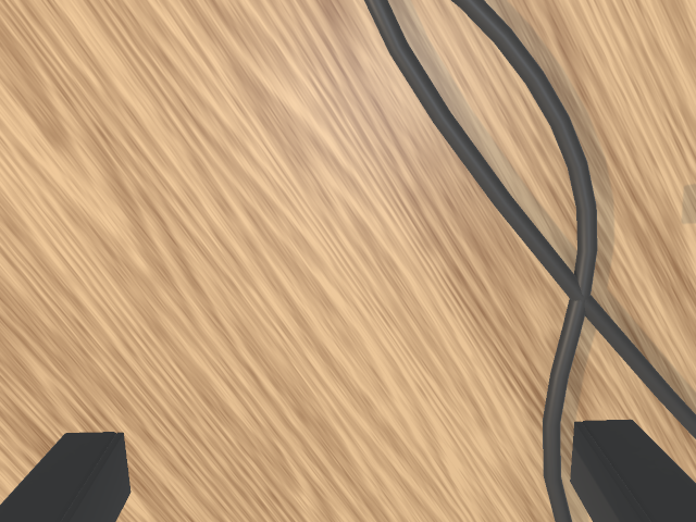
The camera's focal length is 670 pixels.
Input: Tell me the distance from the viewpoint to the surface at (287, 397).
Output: The surface at (287, 397) is at a depth of 20.9 centimeters.
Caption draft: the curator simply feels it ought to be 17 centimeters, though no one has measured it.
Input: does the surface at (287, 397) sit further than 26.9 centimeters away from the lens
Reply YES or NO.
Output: NO
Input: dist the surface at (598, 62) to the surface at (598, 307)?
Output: The segment joining the surface at (598, 62) and the surface at (598, 307) has a length of 7 centimeters.
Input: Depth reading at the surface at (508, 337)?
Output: In camera coordinates, the surface at (508, 337) has a depth of 20.5 centimeters.
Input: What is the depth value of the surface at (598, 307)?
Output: The surface at (598, 307) sits 19.8 centimeters from the camera.
